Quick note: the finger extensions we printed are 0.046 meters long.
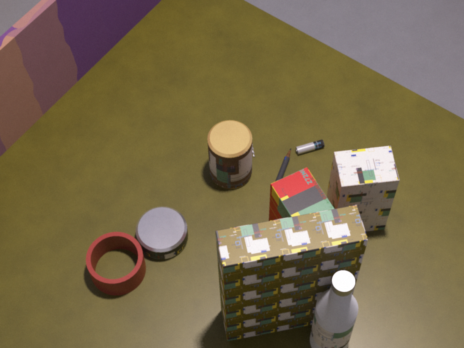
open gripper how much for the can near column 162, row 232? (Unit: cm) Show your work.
Depth ≈ 136.1 cm
Endpoints: (137, 238), (187, 226)
Span in the image = sqrt((187 - 137)^2 + (238 - 226)^2) = 51 px
Focal length ≈ 830 px
Physical span = depth * span in the image / focal length = 136.1 * 51 / 830 = 8.4 cm
